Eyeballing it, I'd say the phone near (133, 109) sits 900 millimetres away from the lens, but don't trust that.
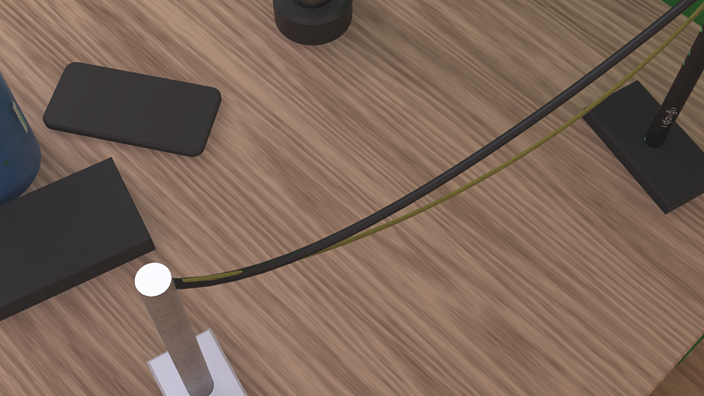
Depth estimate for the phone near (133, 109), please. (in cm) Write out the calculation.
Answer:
Physical span: about 14.2 cm
Opposite edges: (54, 92), (213, 124)
Span in the image = sqrt((213 - 54)^2 + (124 - 92)^2) = 162 px
Focal length: about 930 px
Depth = focal length * physical span / span in the image = 930 * 14.2 / 162 = 81.5 cm
